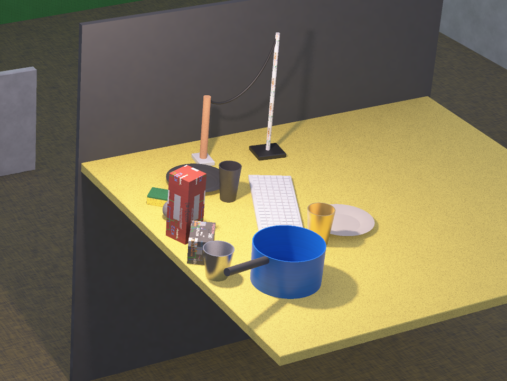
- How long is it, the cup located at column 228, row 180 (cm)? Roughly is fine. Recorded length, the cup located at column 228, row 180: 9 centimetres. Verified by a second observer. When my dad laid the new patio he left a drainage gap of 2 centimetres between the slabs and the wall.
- 9 centimetres.
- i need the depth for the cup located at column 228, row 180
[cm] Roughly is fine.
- 360 centimetres.
